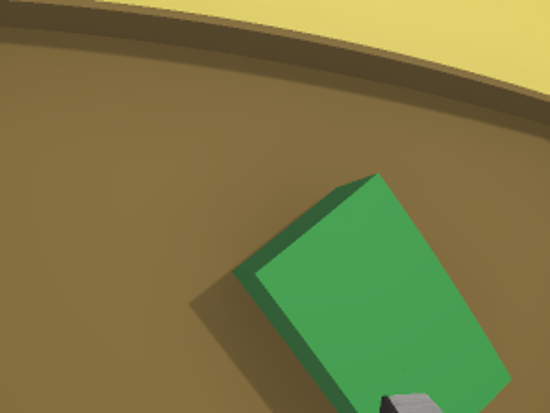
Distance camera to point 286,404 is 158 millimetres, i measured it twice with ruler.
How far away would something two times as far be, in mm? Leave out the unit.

316

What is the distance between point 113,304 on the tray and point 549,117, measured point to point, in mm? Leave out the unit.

144

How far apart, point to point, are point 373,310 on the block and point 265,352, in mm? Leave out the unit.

37

